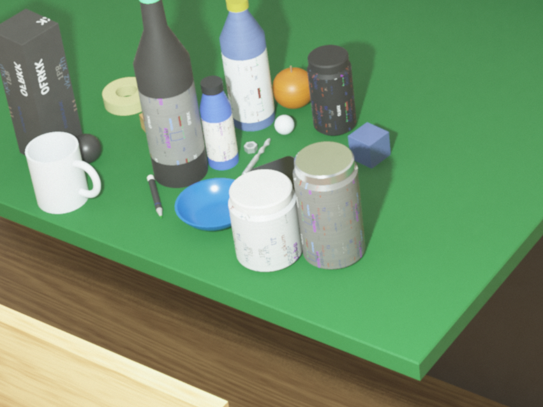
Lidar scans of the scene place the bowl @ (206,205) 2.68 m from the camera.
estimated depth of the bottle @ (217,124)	2.7 m.
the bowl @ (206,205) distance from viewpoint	2.68 m.
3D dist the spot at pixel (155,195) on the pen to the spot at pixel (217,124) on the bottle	0.15 m.
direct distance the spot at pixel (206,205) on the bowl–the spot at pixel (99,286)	1.58 m.
